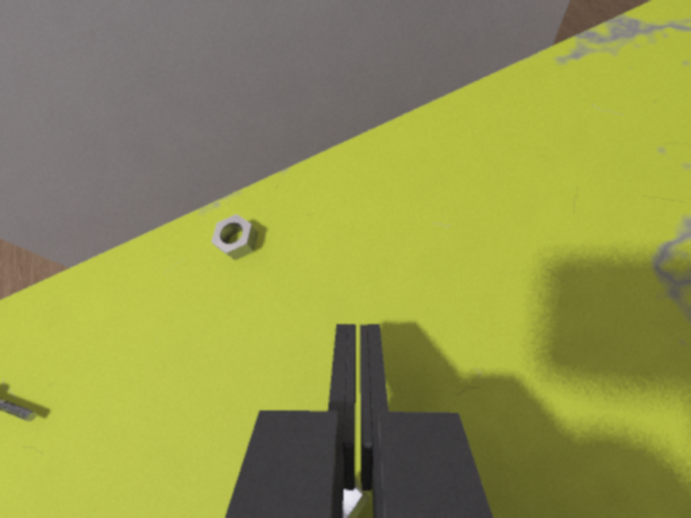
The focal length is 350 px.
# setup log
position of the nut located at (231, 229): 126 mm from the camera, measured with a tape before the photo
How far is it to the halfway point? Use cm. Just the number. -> 6.3
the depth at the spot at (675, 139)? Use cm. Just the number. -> 11.5
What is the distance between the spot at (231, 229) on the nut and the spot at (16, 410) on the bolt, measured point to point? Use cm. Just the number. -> 8.6
